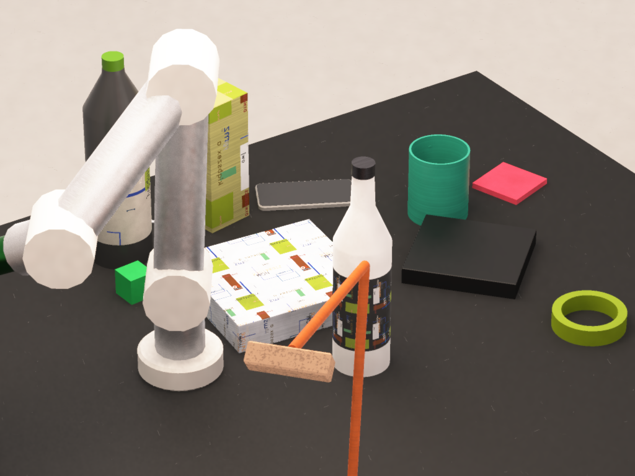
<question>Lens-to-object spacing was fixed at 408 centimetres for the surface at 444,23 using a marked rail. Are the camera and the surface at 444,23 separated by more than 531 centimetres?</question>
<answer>nope</answer>
